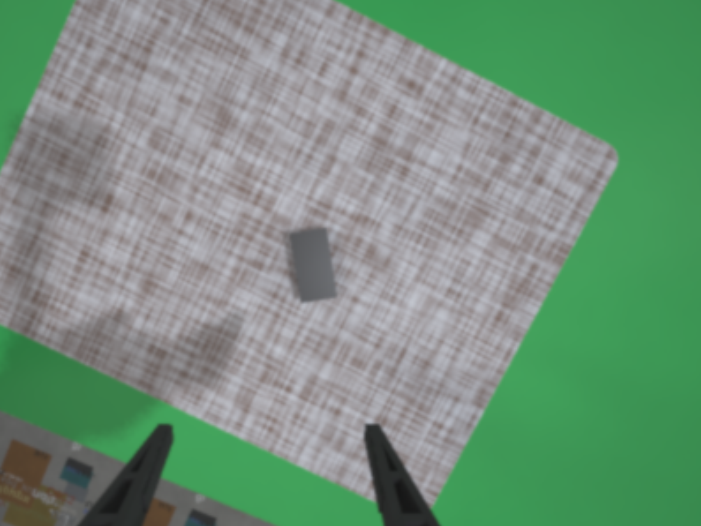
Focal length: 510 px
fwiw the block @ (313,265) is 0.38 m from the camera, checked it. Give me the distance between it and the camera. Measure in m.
0.38 m
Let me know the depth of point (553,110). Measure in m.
0.43 m
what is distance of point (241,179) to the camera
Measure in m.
0.39 m
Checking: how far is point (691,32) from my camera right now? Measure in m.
0.44 m
